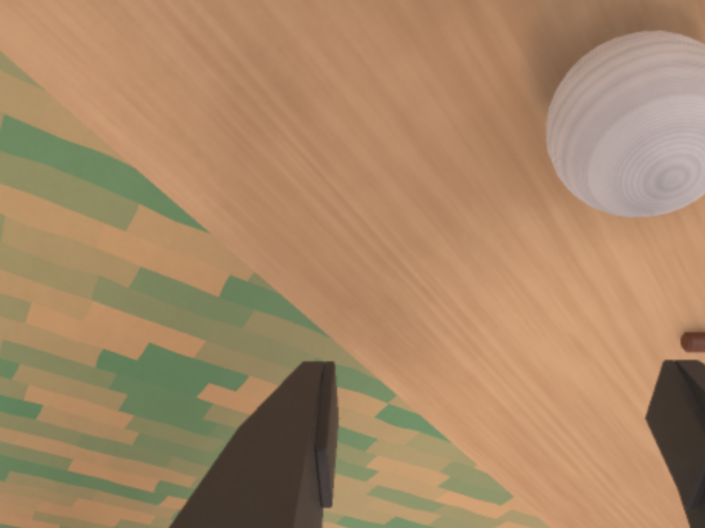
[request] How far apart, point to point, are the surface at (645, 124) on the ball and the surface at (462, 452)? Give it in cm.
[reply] ~18.6 centimetres
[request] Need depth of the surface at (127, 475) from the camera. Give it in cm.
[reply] ~28 centimetres
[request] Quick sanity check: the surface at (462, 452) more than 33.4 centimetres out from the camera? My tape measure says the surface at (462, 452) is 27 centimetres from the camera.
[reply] no
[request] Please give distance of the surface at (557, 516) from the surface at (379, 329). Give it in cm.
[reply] ~17.2 centimetres
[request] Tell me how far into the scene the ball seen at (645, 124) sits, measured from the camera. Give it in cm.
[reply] ~11.8 centimetres
